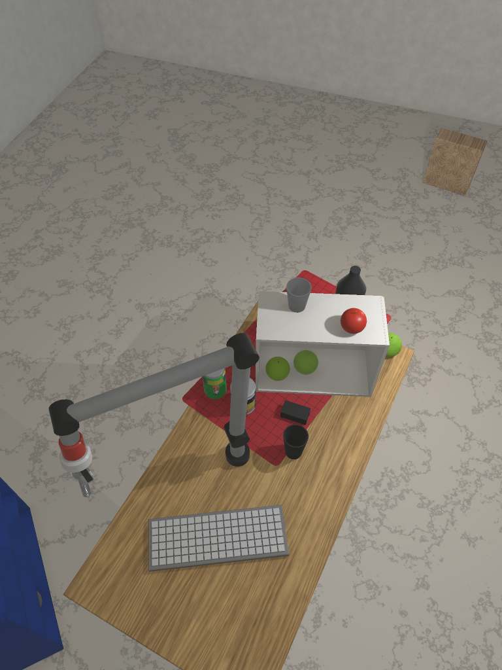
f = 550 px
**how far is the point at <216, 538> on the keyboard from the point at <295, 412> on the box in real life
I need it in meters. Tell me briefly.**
Somewhere around 0.42 m.

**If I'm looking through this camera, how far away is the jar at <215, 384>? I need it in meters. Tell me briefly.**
Estimated at 1.62 m.

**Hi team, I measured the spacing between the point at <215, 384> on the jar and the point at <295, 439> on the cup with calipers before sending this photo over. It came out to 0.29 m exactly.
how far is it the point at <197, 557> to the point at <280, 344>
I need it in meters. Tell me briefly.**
I get 0.72 m.

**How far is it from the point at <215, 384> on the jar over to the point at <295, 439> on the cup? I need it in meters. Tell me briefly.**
I'll go with the given 0.29 m.

